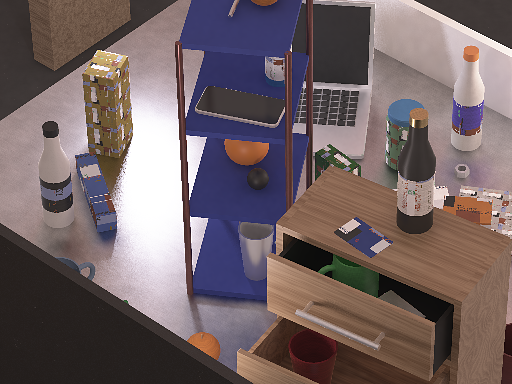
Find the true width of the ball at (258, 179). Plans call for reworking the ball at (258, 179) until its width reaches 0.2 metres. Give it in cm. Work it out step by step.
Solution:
Distance from the camera ~ 423.1 cm
Opposite edges: (247, 179), (268, 179)
Apparent size = 268 - 247 = 21 px
Focal length ~ 2340 px
Actual size = distance from the camera * apparent size / focal length = 423.1 * 21 / 2340 = 3.8 cm
